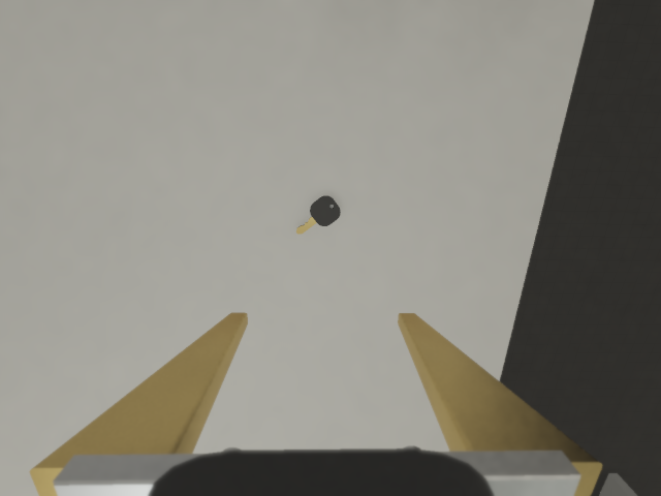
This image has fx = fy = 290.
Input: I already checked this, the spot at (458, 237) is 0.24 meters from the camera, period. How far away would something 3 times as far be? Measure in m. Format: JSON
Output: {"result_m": 0.72}
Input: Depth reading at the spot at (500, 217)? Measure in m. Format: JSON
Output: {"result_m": 0.24}
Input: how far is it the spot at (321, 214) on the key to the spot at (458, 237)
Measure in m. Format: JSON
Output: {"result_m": 0.11}
